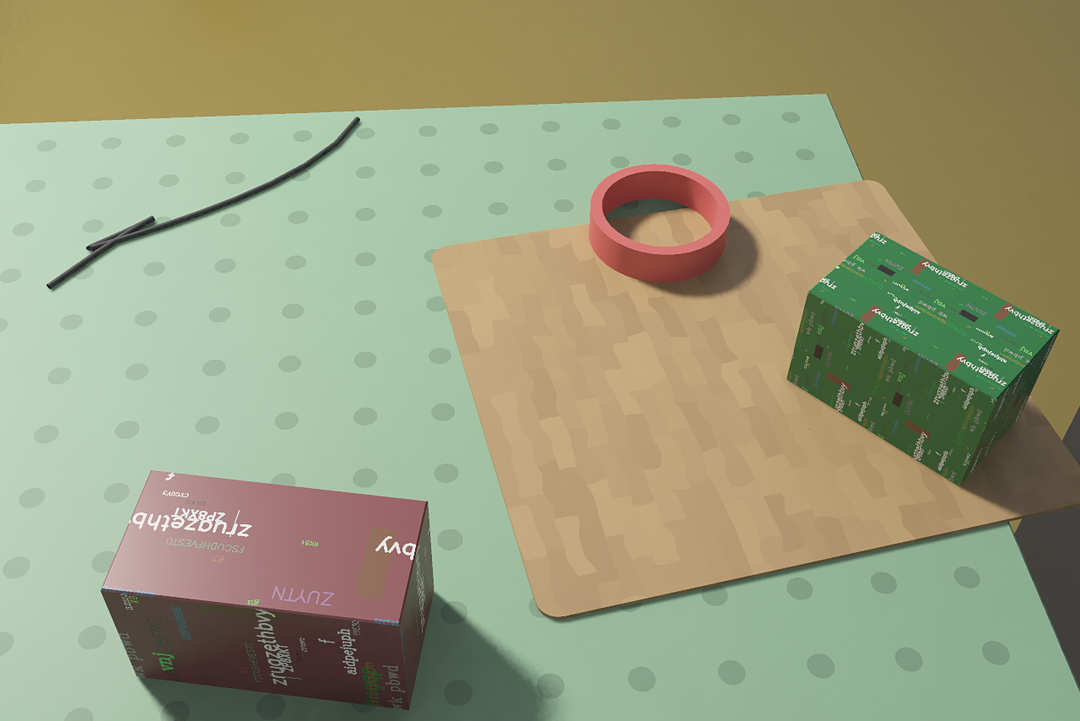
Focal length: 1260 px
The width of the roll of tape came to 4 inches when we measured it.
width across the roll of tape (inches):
4
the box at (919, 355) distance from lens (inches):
30
